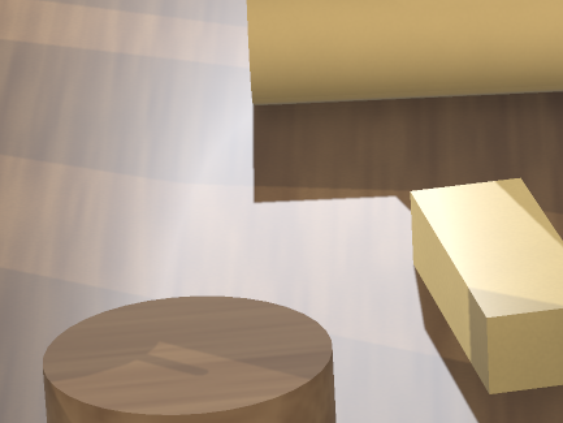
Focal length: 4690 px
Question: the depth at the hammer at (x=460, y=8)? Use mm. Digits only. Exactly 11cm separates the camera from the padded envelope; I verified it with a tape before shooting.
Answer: 922

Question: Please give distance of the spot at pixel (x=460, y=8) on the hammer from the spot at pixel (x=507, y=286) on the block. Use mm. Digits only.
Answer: 123

